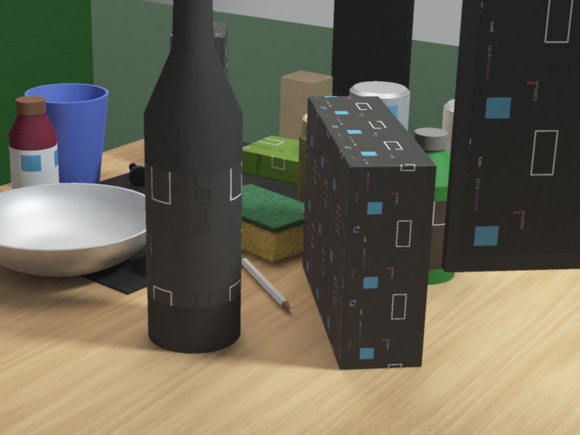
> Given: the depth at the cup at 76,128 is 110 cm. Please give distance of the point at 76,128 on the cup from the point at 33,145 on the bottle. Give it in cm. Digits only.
6.6
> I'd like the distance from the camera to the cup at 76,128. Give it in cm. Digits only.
110
